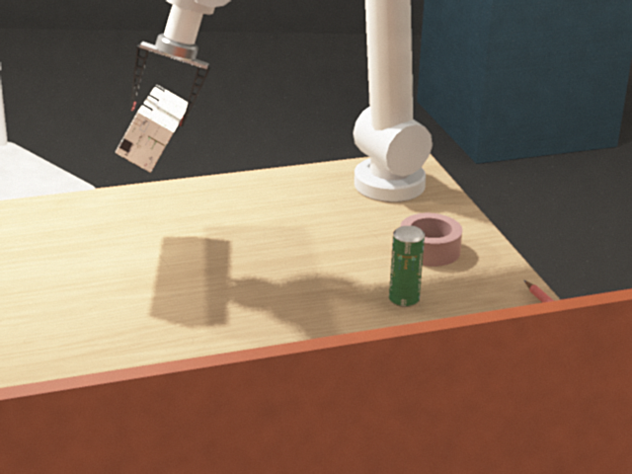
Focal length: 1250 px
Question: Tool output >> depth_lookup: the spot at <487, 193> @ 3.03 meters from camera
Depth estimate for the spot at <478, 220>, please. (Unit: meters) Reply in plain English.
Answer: 1.73 meters from the camera.

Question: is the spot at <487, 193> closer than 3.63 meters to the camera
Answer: Yes

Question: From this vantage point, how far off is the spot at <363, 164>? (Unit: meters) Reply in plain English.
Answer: The depth is 1.82 meters.

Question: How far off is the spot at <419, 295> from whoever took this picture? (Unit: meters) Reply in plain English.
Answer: It's 1.54 meters away.

